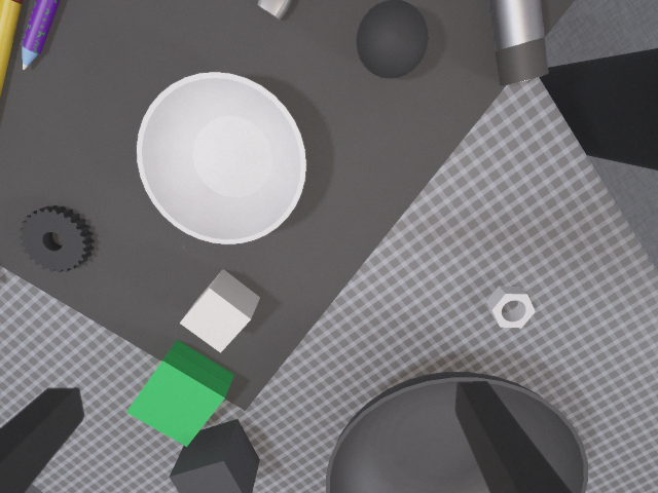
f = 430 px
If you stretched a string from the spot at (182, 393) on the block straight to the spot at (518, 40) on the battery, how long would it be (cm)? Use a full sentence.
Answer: A straight line from the spot at (182, 393) on the block to the spot at (518, 40) on the battery would be 31 cm long.
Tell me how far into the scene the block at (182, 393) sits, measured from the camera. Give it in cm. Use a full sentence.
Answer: The block at (182, 393) has a depth from the camera of 31 cm.
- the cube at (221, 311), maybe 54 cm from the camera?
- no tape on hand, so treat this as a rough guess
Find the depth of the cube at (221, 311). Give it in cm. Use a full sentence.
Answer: The camera is separated from the cube at (221, 311) by 28 cm.
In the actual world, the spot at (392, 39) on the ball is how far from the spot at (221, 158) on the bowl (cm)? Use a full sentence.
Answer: A string stretched from the spot at (392, 39) on the ball to the spot at (221, 158) on the bowl would measure 13 cm.
